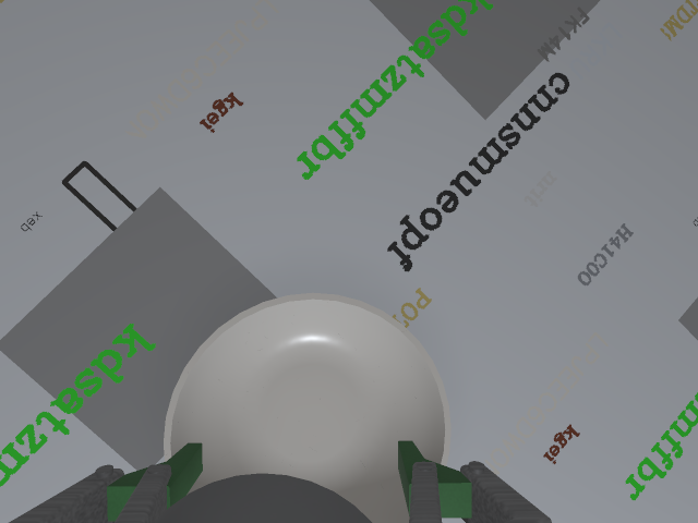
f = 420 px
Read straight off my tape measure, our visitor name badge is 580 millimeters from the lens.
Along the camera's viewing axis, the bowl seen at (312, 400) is 225 millimeters out.
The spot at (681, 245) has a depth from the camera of 257 millimeters.
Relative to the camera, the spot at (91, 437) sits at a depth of 216 millimeters.
